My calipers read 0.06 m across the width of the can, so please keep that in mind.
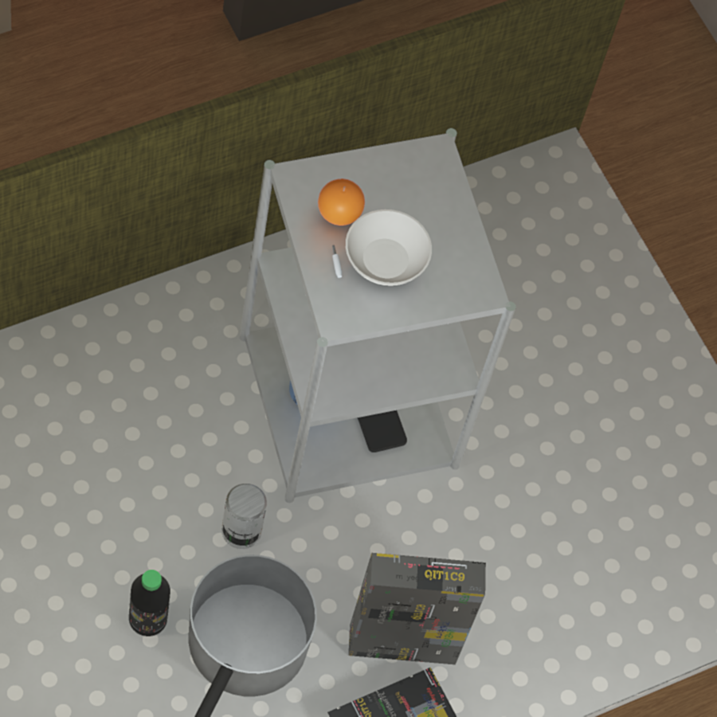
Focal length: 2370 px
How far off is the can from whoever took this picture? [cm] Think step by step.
Real size = 6.0 cm (given)
Edge pixels: (224, 512), (263, 519)
Size in the image = sqrt((263 - 224)**2 + (519 - 512)**2) = 40 px
Distance from the camera = focal length * real size / size in the image = 2370 * 6.0 / 40 = 355.5 cm
